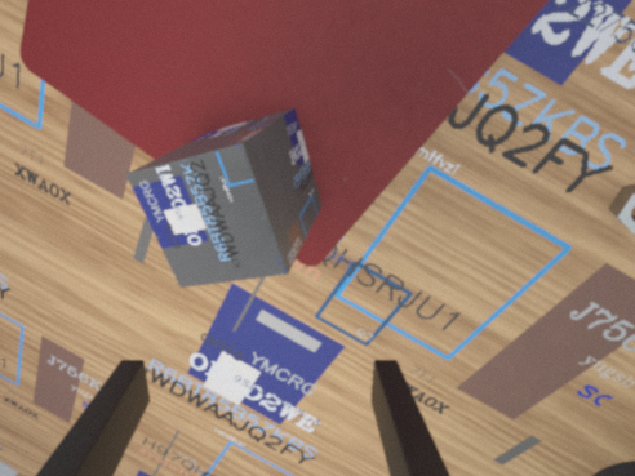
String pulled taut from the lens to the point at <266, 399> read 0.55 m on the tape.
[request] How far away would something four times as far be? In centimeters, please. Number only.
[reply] 220
